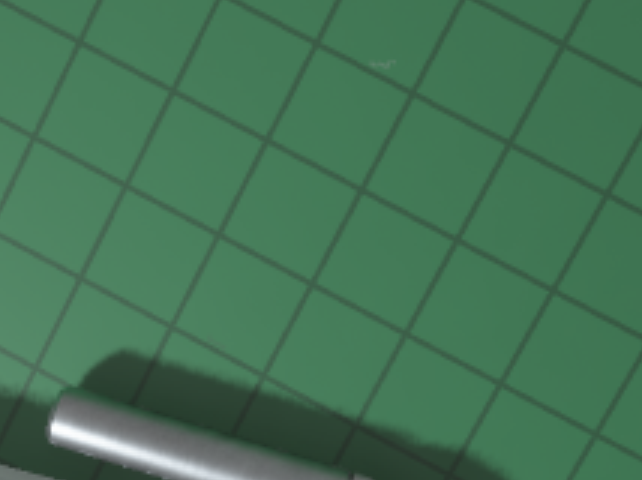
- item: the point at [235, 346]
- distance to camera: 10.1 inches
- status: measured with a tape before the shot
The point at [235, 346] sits 10.1 inches from the camera.
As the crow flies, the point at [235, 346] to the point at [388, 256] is 1.3 inches.
